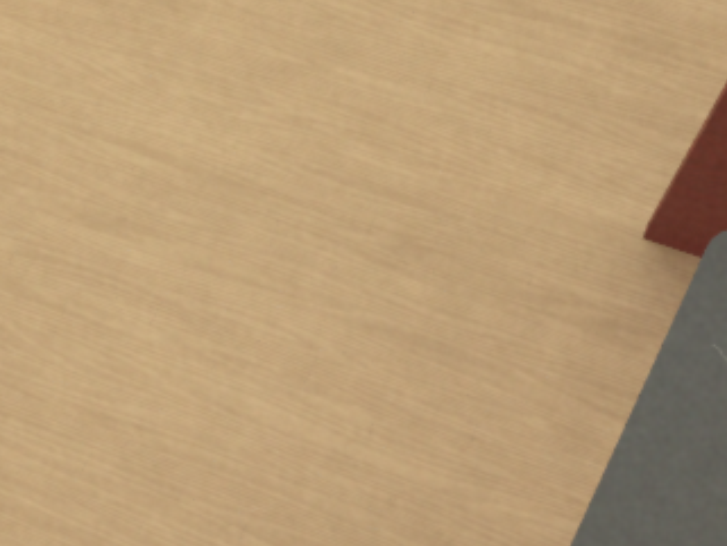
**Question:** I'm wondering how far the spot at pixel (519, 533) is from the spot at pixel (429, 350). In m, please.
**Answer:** 0.22 m

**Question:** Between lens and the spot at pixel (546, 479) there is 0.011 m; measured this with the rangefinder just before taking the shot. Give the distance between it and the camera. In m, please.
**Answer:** I think there's been a mix-up: it looks like 1.24 m, not 0.011 m.

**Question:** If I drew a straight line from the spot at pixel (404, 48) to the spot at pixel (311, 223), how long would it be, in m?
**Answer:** 0.26 m

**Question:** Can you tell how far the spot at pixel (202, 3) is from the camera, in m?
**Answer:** 1.46 m

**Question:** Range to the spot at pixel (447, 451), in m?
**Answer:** 1.25 m

